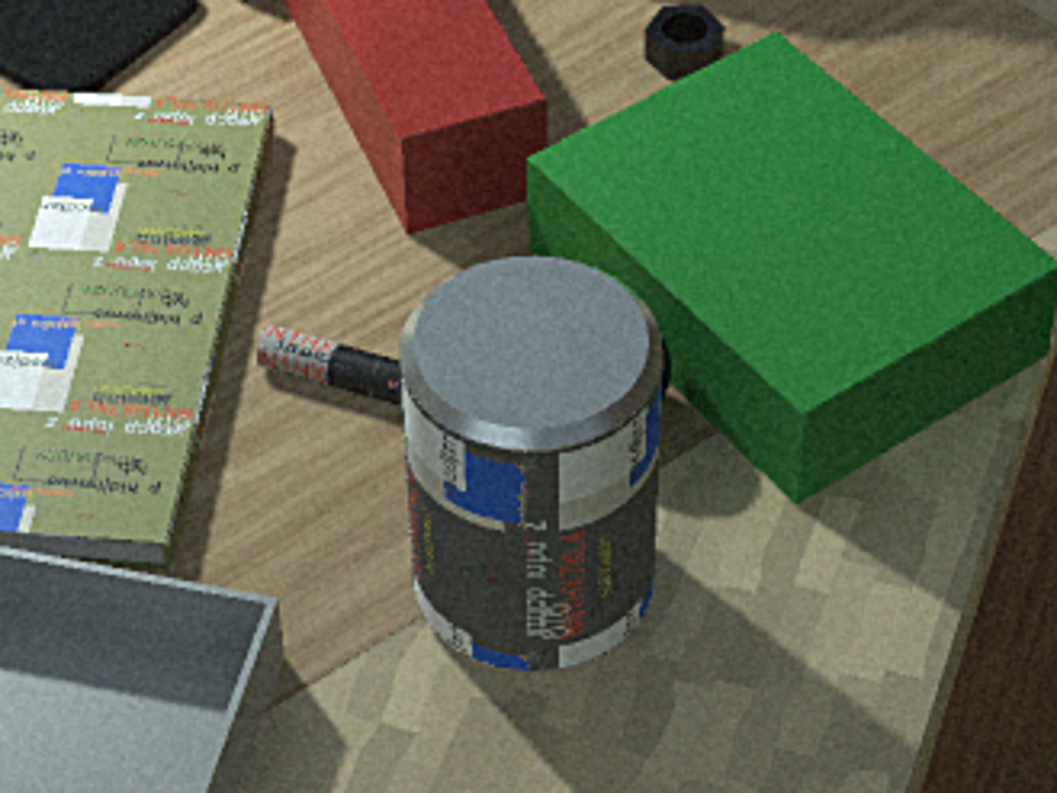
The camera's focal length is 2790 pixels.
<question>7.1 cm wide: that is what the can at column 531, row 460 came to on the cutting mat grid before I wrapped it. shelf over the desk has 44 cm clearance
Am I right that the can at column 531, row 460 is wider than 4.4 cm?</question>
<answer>Yes.</answer>
